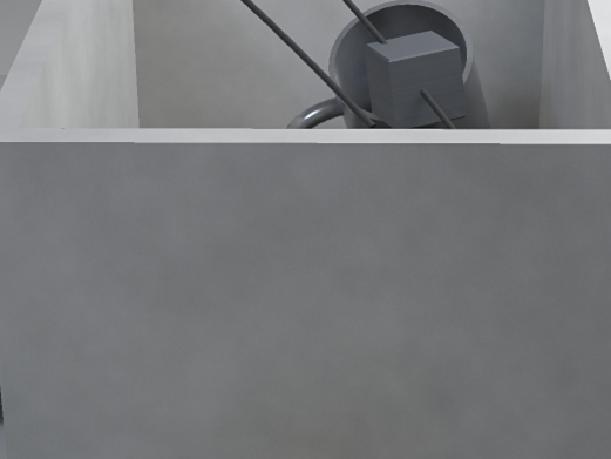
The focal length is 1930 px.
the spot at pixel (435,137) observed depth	731 mm
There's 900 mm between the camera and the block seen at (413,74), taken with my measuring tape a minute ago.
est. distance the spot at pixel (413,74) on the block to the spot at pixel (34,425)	248 mm
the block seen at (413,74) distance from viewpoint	900 mm
